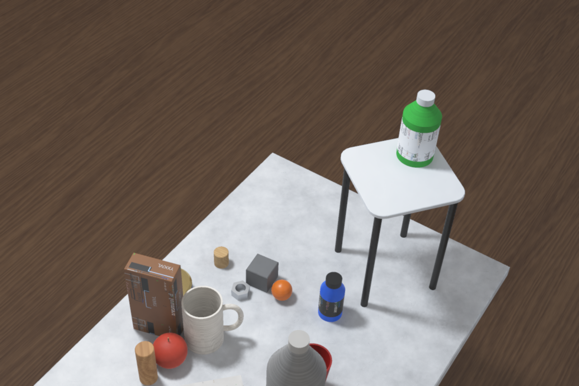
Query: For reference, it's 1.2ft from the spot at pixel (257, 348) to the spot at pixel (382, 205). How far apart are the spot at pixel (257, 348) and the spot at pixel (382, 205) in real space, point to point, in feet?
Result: 1.2ft
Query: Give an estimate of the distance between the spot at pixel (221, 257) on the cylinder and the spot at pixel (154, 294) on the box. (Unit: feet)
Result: 0.7ft
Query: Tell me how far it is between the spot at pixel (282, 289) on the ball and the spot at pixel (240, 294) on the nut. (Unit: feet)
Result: 0.3ft
